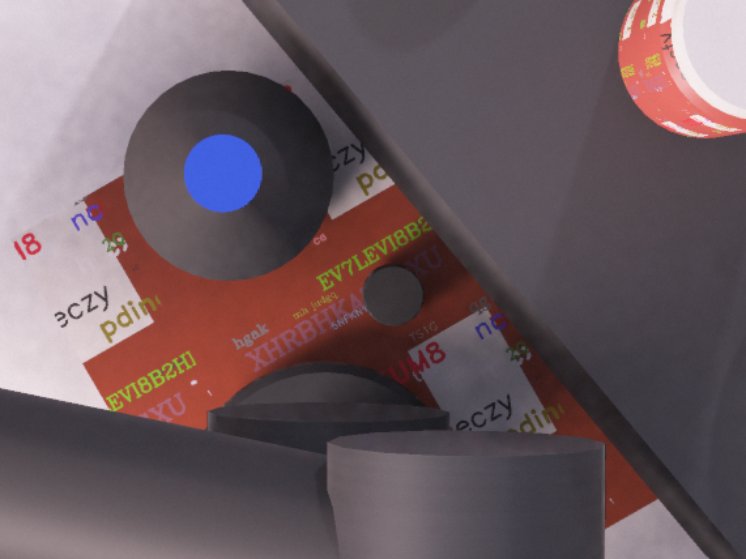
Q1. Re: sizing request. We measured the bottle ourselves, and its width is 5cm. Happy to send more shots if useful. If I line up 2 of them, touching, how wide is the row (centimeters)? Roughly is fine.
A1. It works out to 10cm.

